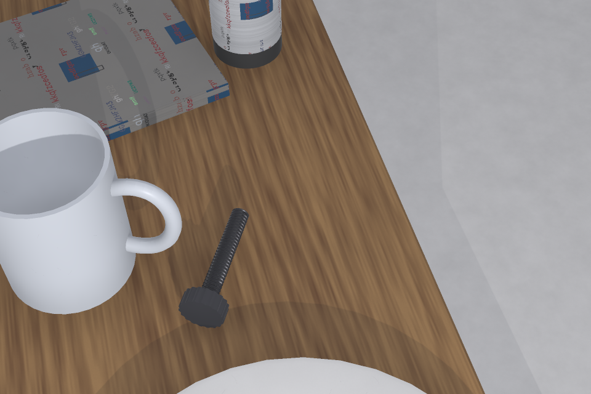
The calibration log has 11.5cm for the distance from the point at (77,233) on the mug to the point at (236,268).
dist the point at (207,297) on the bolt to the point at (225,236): 5.2cm.
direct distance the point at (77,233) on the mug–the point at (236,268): 11.5cm.
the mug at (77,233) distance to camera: 50cm.
